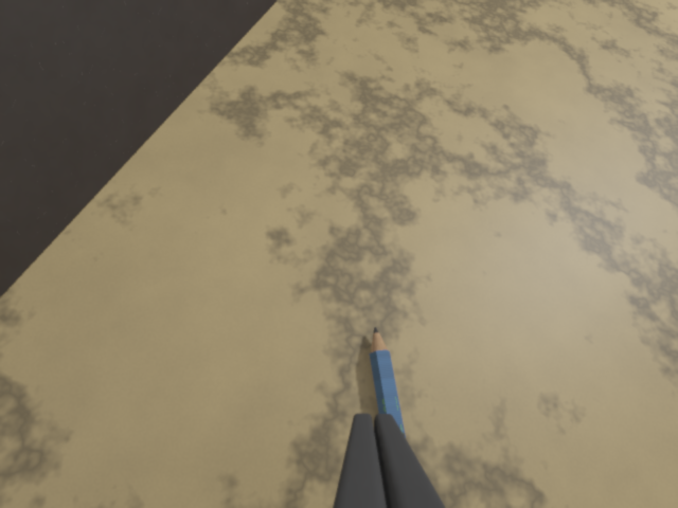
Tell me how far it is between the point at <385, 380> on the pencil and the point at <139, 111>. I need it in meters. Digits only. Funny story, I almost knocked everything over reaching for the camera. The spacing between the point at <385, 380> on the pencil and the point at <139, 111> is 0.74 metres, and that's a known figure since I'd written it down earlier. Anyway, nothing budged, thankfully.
0.74
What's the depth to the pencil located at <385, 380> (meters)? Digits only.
0.16
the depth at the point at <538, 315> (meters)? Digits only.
0.19
